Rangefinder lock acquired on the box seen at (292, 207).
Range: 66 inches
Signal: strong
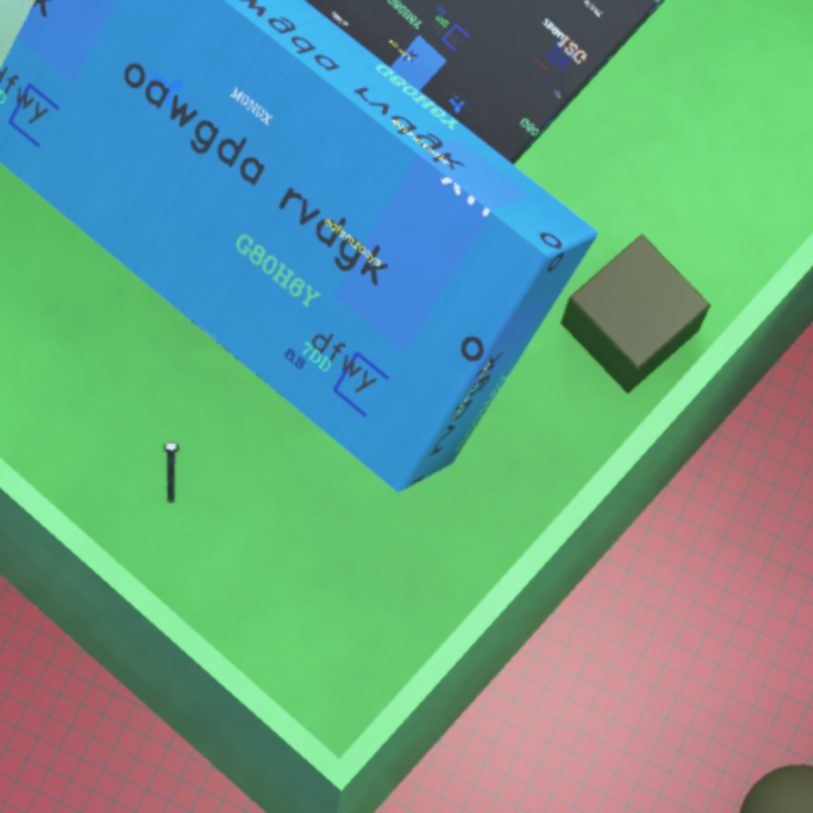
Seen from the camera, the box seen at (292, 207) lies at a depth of 66 inches.
